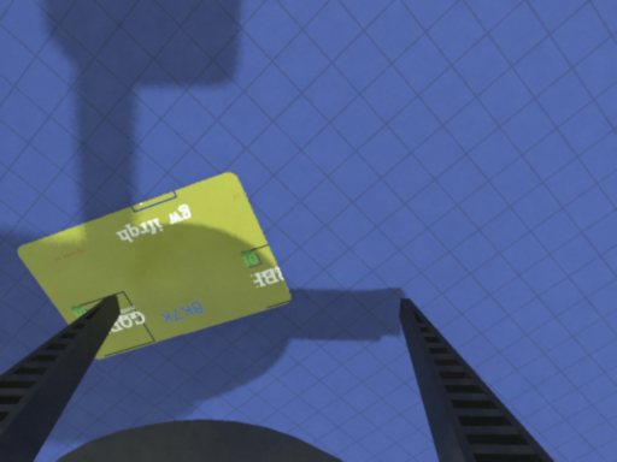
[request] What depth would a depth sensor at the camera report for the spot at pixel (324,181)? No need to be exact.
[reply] 14 centimetres
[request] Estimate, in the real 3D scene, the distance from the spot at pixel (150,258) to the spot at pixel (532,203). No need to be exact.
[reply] 13 centimetres
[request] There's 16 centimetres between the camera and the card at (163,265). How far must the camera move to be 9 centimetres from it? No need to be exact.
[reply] 7 centimetres
